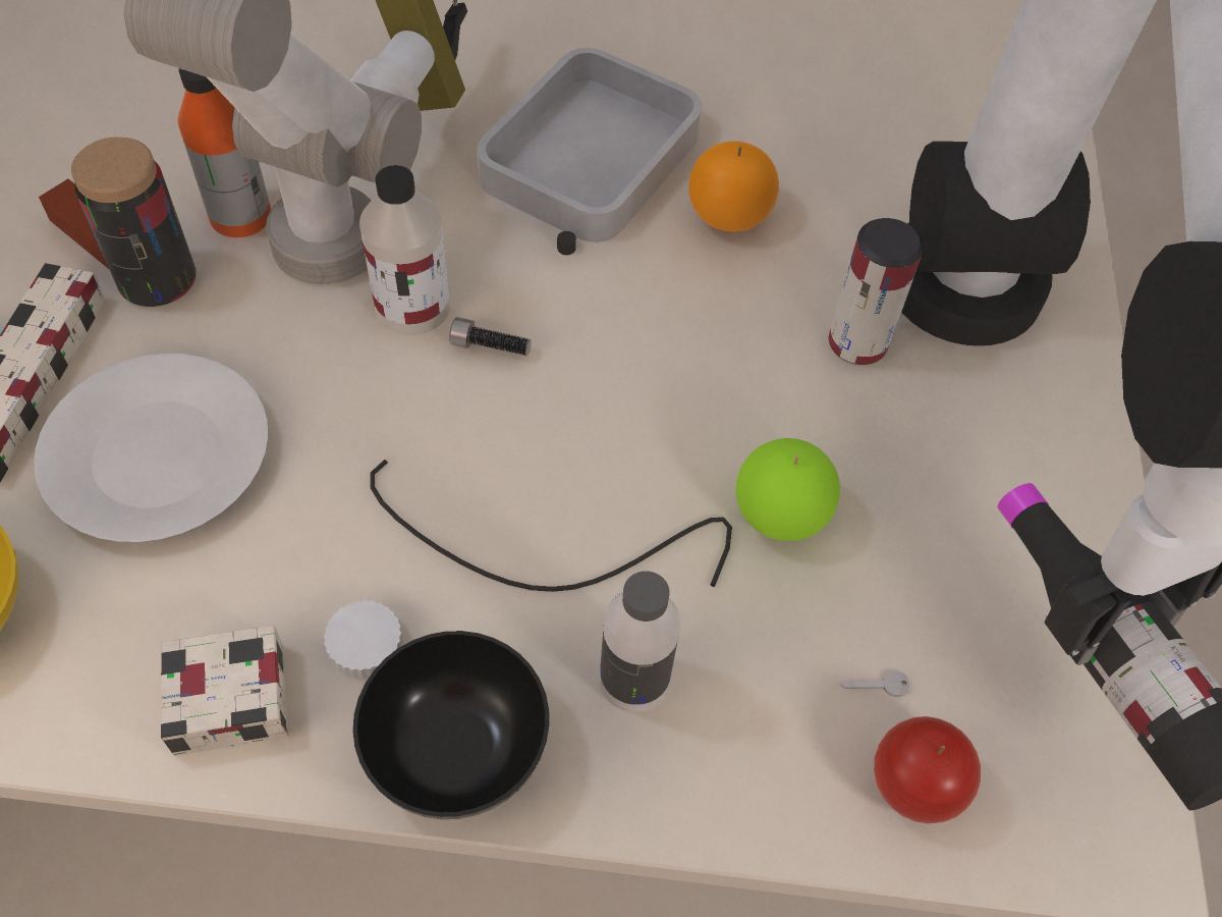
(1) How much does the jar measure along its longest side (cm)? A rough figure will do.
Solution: 15 centimeters
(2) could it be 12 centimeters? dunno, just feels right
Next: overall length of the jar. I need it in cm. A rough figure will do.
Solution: 15 centimeters
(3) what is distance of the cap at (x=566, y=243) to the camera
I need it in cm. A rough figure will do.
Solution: 114 centimeters
